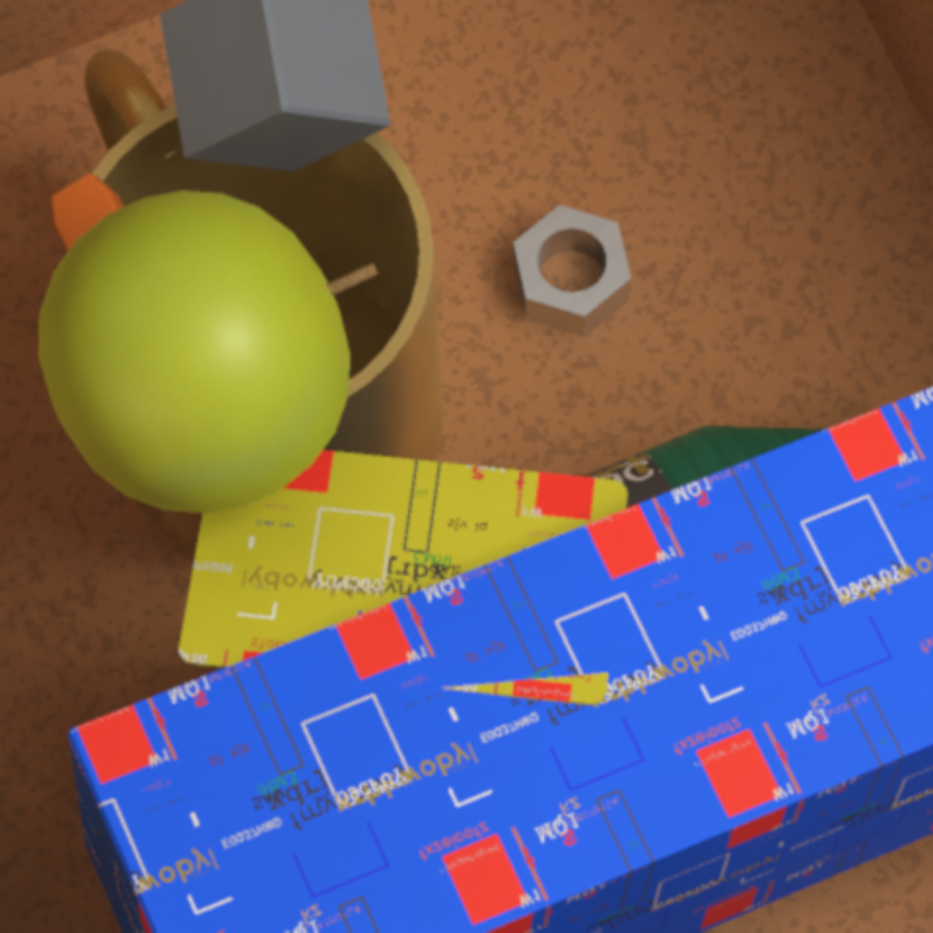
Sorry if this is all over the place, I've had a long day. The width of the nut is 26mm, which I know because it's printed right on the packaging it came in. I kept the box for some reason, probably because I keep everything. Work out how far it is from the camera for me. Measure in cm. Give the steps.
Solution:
Real size = 2.6 cm, as given
Edges: (520, 283), (624, 260)
Size in the image = √((624 - 520)² + (283 - 260)²) = 107 px
Focal length ≈ 3930 px
Distance from the camera = focal length × real size / size in the image = 3930 × 2.6 / 107 = 95.5 cm
